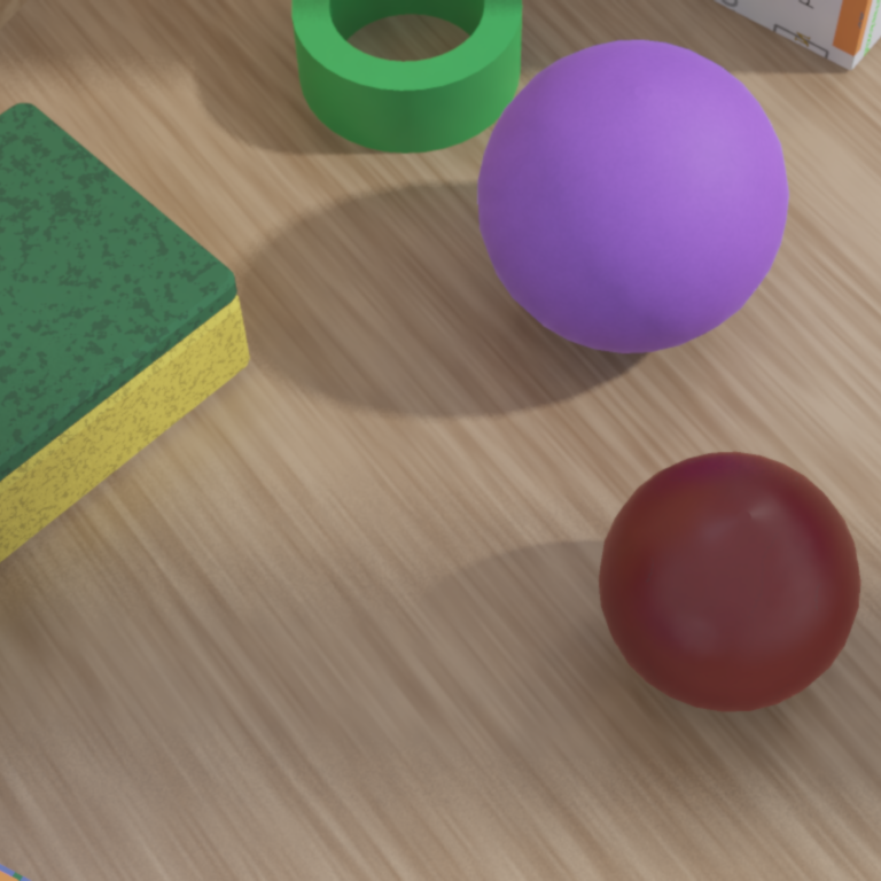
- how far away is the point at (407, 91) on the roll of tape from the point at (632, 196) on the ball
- 7.4 cm
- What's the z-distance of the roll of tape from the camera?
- 36.8 cm
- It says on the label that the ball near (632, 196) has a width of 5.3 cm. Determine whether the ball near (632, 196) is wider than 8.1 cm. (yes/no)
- no
